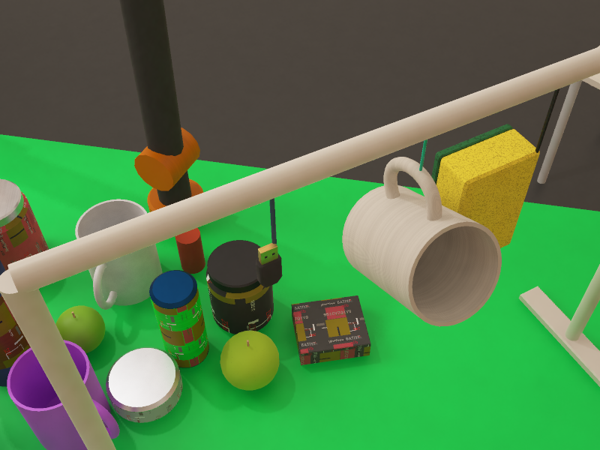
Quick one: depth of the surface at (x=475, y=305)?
48.9 centimeters

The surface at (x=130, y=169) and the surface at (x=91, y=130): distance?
155 centimeters

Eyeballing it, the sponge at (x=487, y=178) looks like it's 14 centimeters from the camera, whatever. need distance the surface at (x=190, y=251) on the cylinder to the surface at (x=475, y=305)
49.9 centimeters

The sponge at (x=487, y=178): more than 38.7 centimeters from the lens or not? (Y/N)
Y

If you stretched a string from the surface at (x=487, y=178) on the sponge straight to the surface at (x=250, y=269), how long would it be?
37.9 centimeters

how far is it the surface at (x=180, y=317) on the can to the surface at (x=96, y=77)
220.2 centimeters

